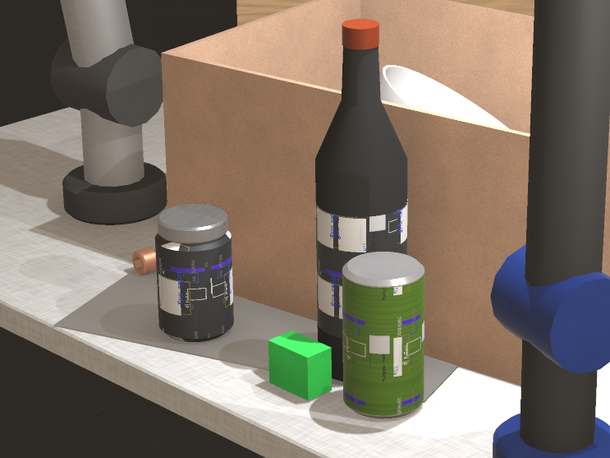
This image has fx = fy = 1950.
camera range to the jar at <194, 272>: 1.68m
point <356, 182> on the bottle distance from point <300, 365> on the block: 0.16m
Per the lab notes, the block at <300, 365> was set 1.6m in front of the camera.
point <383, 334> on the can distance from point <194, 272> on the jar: 0.22m
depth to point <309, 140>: 1.69m
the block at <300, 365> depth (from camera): 1.6m
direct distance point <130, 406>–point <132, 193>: 1.07m
